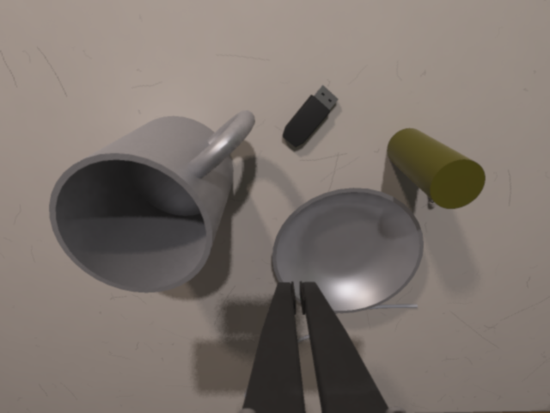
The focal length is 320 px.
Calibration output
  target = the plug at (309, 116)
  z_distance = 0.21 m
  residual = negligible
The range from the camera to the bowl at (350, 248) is 0.259 m.
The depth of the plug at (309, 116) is 0.21 m.
